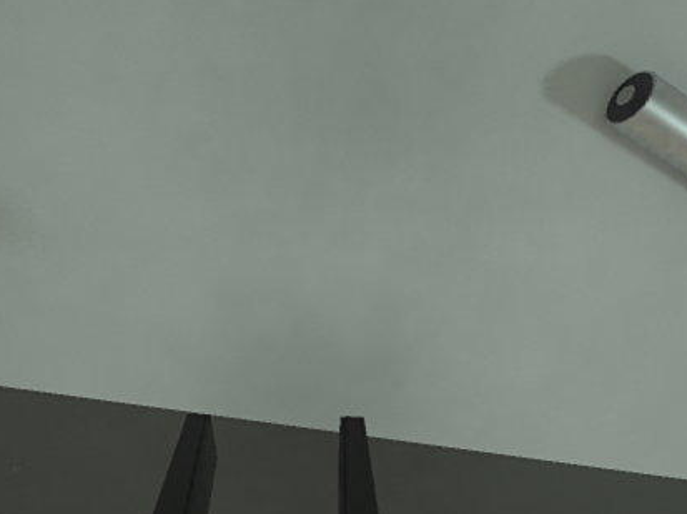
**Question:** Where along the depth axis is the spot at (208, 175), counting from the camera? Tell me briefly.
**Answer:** That's 16.5 cm.

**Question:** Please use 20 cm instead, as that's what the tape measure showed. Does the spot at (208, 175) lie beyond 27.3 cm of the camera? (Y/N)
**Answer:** N

